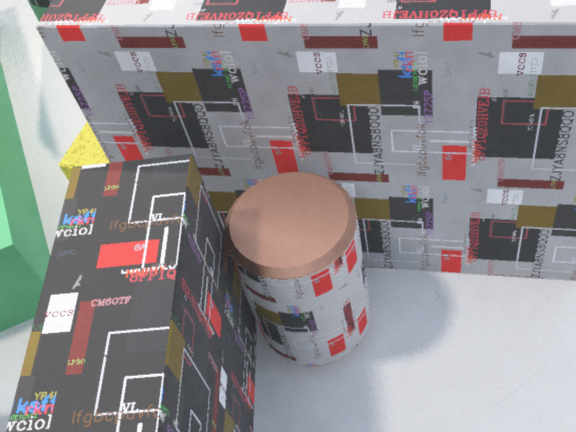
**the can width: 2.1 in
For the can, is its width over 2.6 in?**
No

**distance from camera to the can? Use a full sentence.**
The camera sees the can at a depth of 10.9 in.

